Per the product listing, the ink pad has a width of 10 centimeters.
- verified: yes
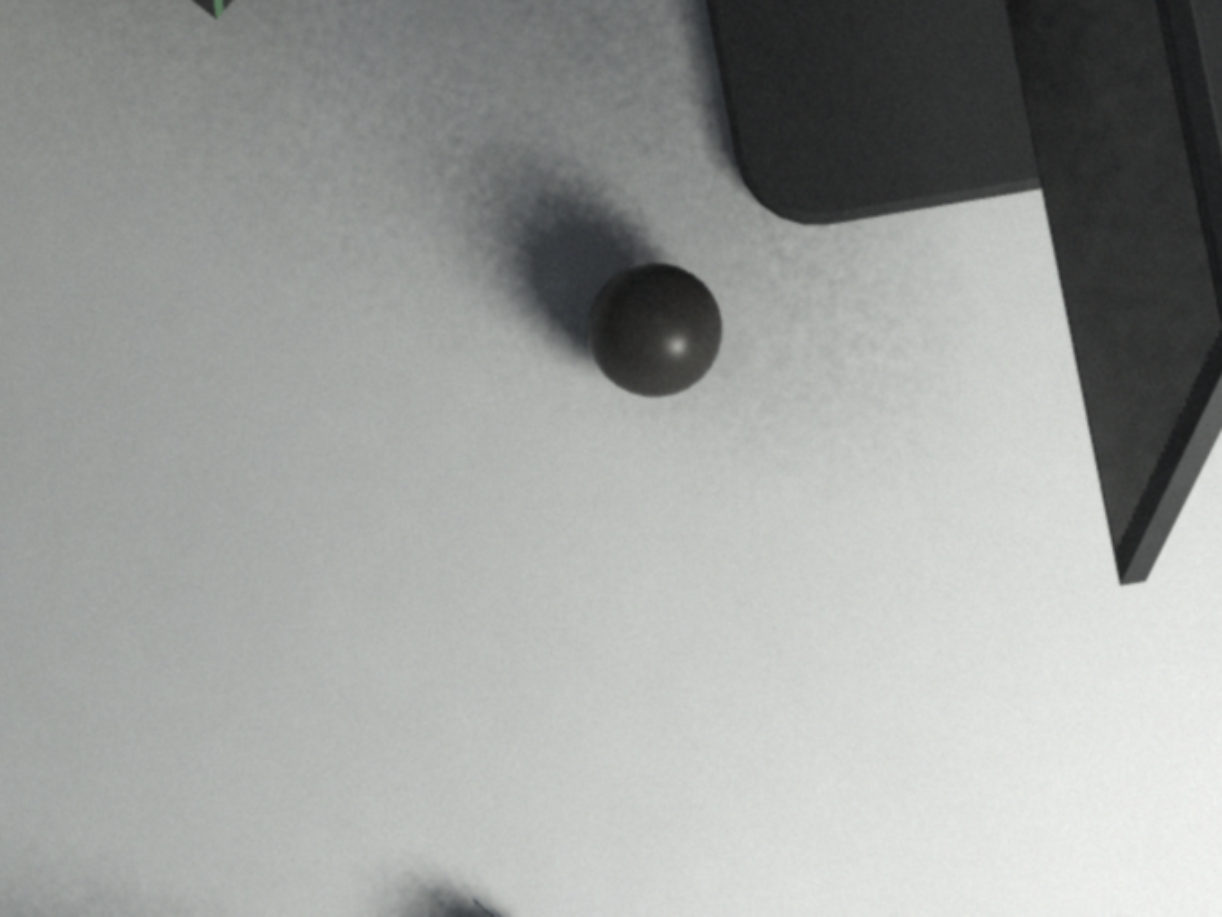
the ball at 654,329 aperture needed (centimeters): 4
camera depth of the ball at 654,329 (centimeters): 221
